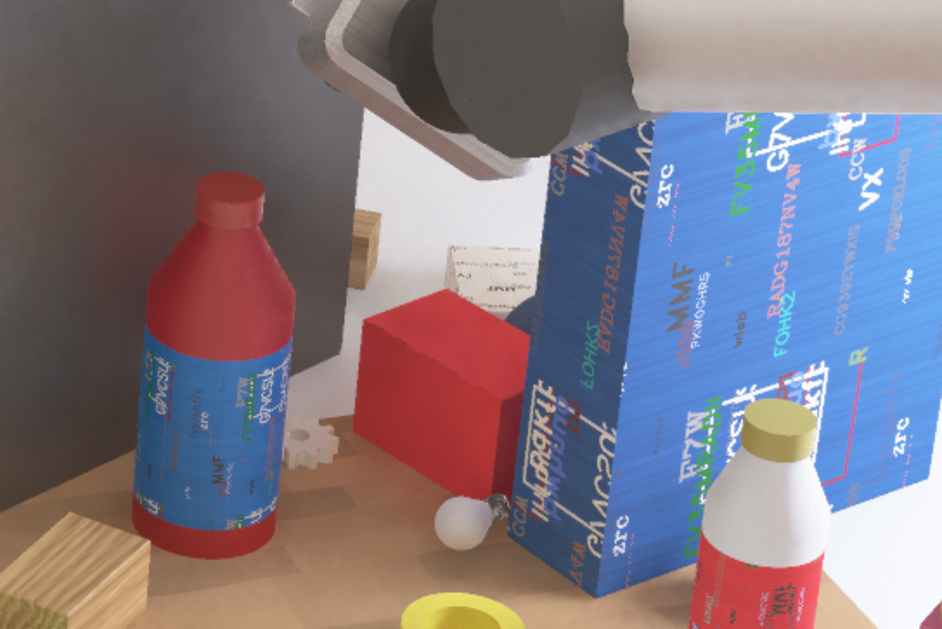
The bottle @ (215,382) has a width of 0.06 meters.
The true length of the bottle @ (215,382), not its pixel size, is 0.18 meters.
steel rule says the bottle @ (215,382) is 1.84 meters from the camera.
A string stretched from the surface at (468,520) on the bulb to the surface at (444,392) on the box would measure 0.07 meters.
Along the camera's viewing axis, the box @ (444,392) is 1.92 meters out.
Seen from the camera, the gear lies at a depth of 1.96 meters.
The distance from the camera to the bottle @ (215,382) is 1.84 meters.
